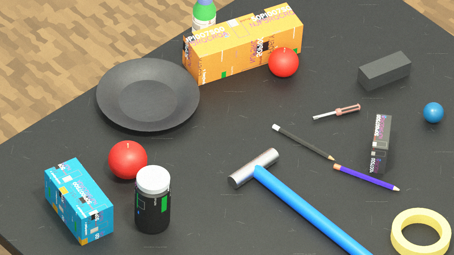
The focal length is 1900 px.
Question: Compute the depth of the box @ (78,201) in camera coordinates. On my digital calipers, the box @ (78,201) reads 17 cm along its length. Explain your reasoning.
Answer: Actual size: about 17.0 cm, as given
Endpoints: (53, 167), (104, 235)
Size in the image = sqrt((104 - 53)^2 + (235 - 167)^2) = 85 px
Depth = focal length * actual size / size in the image = 1900 * 17.0 / 85 = 380.0 cm
